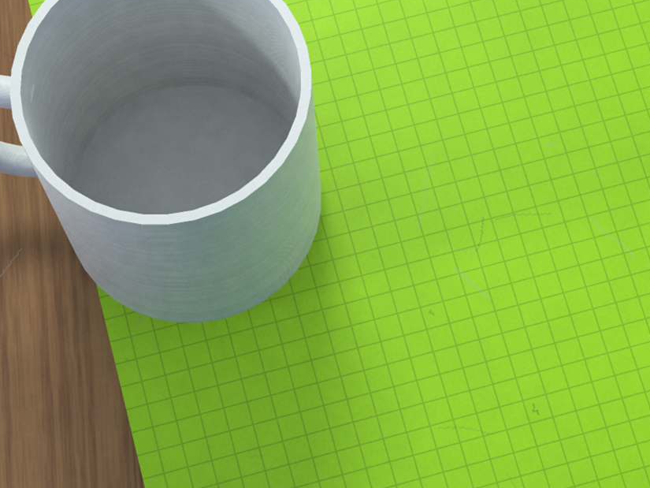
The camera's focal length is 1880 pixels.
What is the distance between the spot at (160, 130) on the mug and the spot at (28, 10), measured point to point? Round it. Around 7 cm
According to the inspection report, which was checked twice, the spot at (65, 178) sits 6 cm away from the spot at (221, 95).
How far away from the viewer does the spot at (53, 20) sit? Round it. Around 53 cm
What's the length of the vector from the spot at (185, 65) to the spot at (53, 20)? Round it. Around 8 cm
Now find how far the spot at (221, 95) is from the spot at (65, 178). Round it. 6 cm
